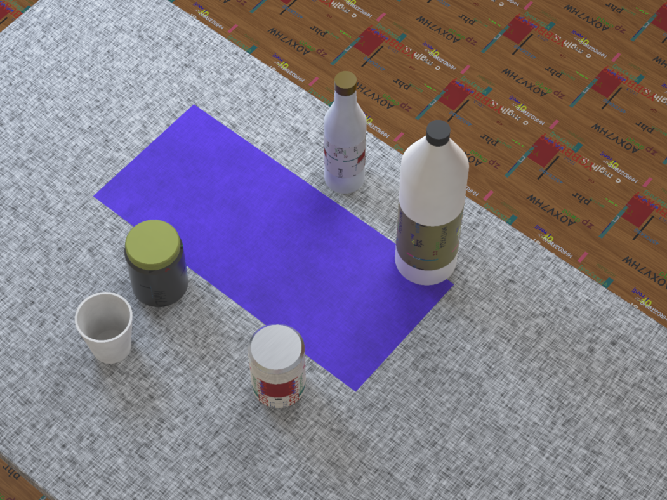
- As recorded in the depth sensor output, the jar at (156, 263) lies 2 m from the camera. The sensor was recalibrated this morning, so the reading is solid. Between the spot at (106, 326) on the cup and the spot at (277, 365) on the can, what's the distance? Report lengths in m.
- 0.28 m.
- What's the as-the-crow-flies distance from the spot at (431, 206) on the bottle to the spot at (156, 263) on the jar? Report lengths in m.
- 0.37 m.
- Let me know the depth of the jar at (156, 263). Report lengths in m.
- 2 m.
